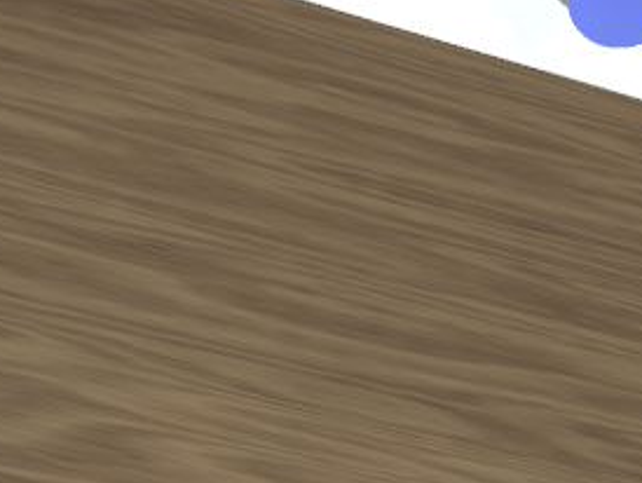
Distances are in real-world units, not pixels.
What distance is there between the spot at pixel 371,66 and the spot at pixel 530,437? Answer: Approximately 406 millimeters.
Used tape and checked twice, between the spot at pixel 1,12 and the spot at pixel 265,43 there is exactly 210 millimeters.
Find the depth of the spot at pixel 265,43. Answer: Approximately 1033 millimeters.
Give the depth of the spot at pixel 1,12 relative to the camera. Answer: Approximately 983 millimeters.
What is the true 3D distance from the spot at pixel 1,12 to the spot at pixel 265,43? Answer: 210 millimeters.
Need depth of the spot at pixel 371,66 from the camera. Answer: Approximately 1042 millimeters.
